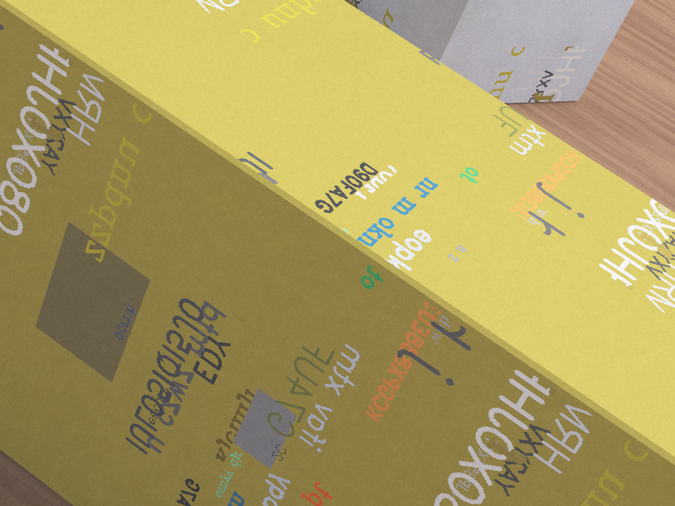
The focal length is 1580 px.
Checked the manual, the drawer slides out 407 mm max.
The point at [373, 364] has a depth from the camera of 277 mm.
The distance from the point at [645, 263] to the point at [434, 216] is 42 mm.
